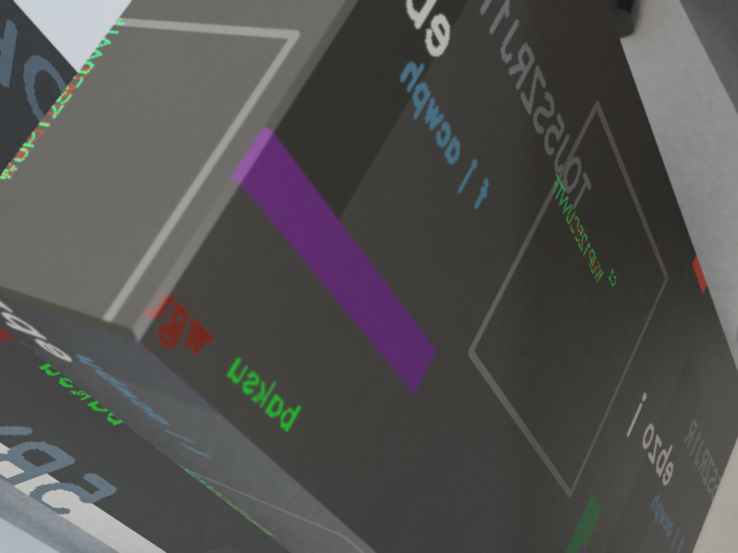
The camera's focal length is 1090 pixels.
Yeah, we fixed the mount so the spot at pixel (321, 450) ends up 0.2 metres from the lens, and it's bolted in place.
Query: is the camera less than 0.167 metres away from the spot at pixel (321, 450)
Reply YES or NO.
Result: NO.
